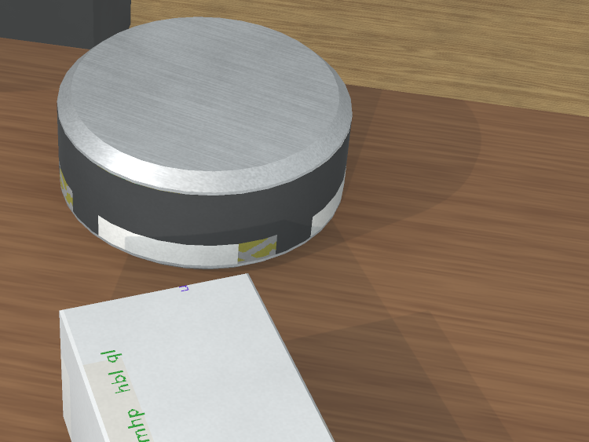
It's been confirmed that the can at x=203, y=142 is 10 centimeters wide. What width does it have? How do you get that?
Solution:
True size = 10.0 cm, as given
No estimate is needed, so the answer is 10.0 cm.
